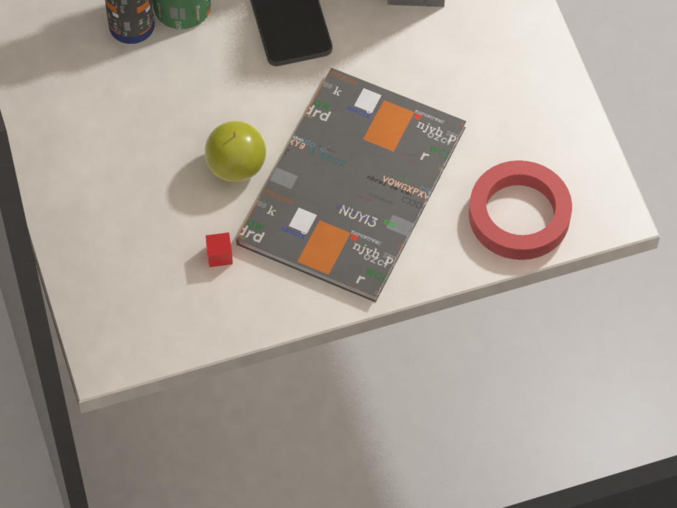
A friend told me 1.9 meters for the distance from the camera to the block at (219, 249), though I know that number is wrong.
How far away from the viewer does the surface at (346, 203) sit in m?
~2.61 meters
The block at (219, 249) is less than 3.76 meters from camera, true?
yes
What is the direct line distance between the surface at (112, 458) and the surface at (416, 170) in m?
~0.74 meters
